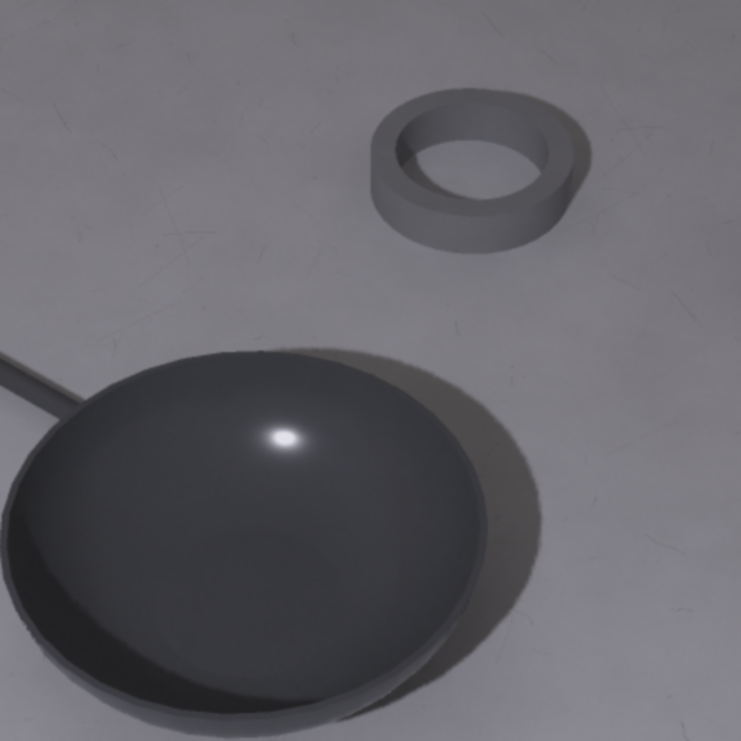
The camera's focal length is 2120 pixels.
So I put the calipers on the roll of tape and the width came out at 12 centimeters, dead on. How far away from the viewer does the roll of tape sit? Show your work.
Physical size ≈ 12.0 cm (from the question)
Opposite edges: (371, 171), (571, 171)
Size in the image = 571 − 371 = 200 px
Distance from the camera = focal length × physical size ÷ size in the image = 2120 × 12.0 ÷ 200 = 127.2 cm
